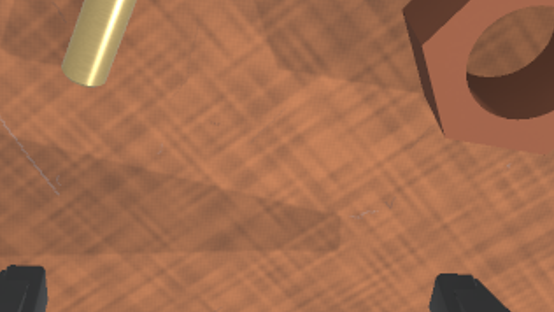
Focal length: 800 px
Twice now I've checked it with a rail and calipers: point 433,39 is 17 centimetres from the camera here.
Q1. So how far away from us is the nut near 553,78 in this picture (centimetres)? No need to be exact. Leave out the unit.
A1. 19

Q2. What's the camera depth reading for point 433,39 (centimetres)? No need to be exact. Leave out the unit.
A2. 17

